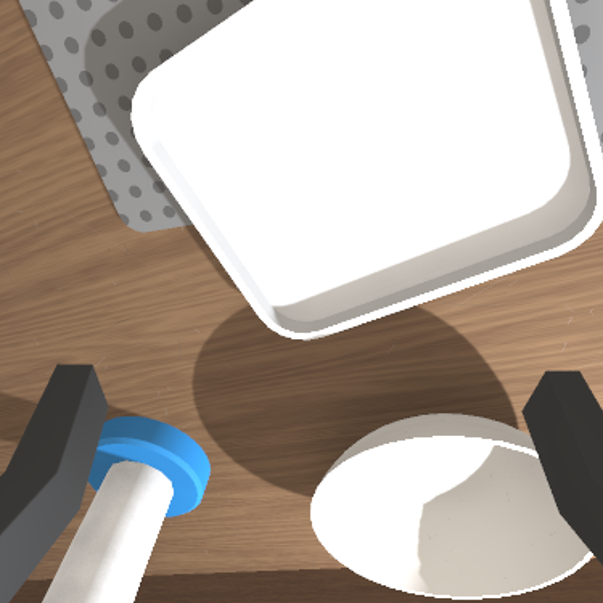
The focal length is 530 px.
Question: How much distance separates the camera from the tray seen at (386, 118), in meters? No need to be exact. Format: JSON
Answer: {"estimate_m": 0.22}

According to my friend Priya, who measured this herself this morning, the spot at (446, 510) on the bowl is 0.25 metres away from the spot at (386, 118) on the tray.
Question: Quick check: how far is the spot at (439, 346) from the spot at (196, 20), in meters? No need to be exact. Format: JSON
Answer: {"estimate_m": 0.18}

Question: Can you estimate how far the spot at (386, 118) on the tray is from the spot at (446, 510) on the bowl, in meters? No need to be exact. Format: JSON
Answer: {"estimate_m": 0.25}

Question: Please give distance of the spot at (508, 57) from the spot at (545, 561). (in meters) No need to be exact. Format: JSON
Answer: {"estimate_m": 0.27}

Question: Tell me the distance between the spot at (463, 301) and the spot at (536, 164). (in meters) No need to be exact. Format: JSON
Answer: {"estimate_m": 0.07}

